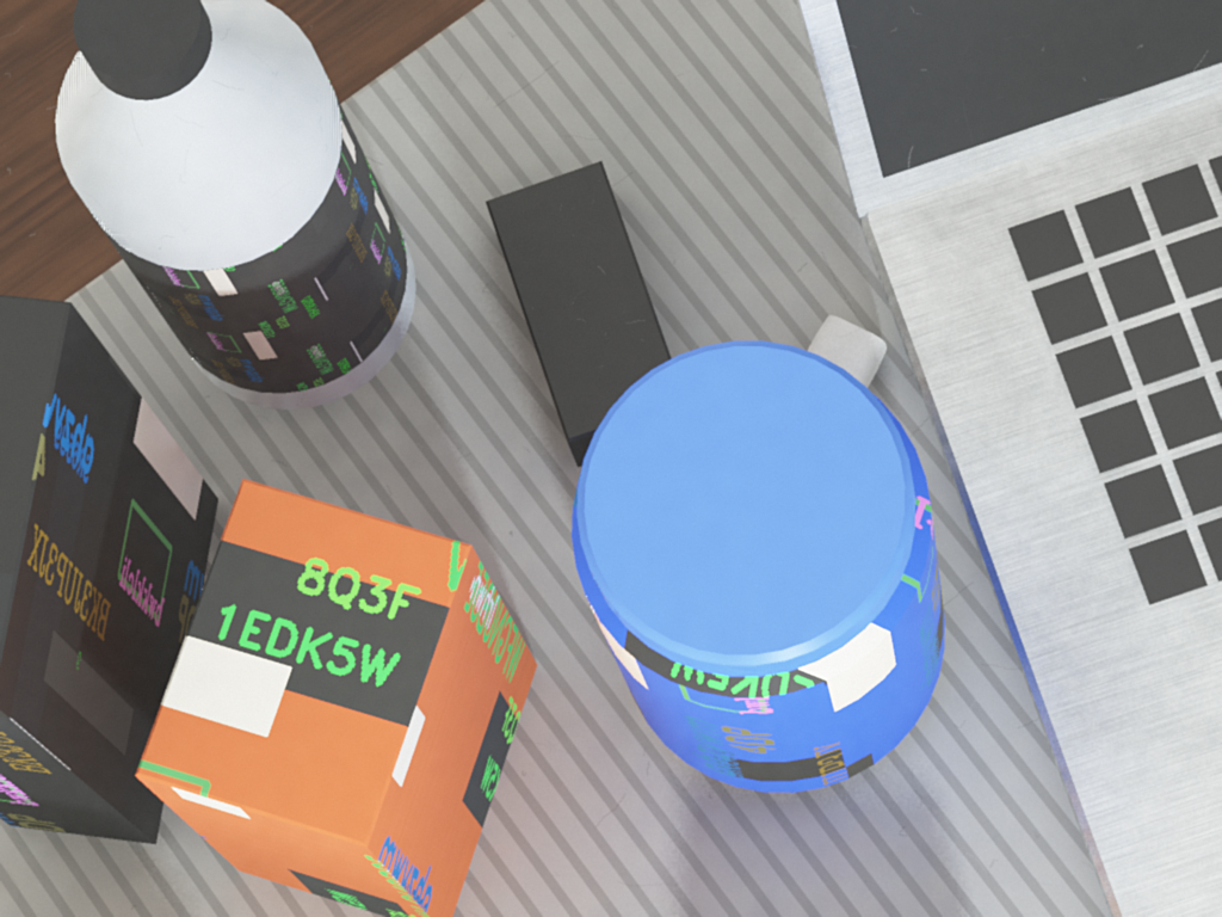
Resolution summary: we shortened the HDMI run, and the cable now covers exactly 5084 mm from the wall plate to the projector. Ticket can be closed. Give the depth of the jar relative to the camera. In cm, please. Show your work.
Physical span ≈ 8.4 cm
Opposite edges: (585, 592), (935, 542)
Apparent span = √((935 − 585)² + (592 − 542)²) = 354 px
Focal length ≈ 3880 px
Distance = focal length × physical span ÷ apparent span = 3880 × 8.4 ÷ 354 = 92.1 cm
